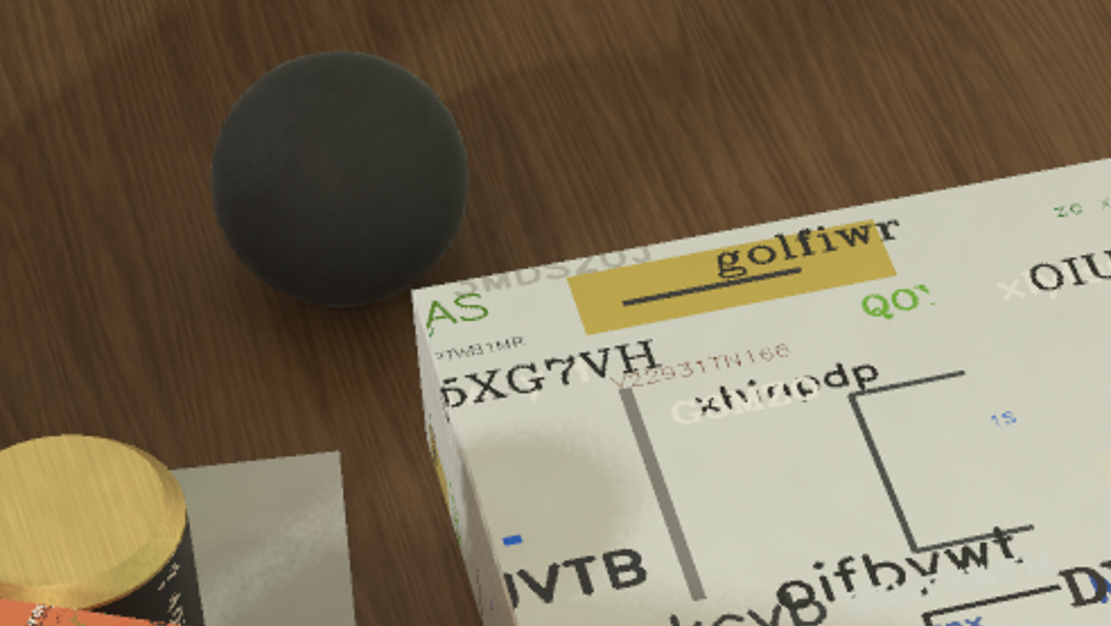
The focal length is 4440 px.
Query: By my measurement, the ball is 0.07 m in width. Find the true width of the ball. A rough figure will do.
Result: 0.07 m
